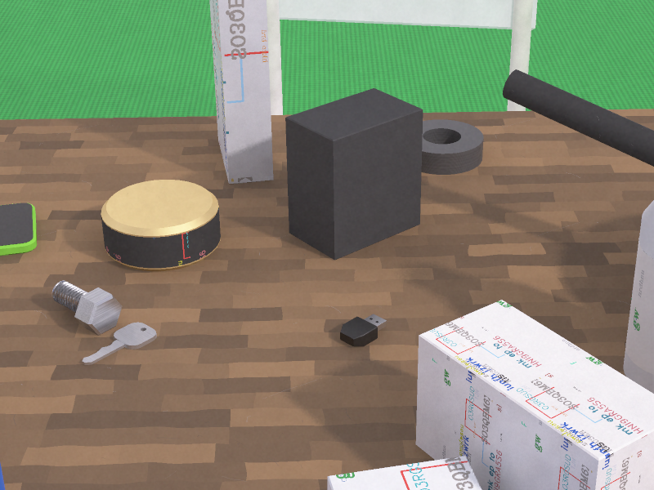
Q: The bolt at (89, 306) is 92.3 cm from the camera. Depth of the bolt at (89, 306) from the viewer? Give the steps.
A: Distance from the camera ~ 92.3 cm (given)
Answer: 92.3 cm
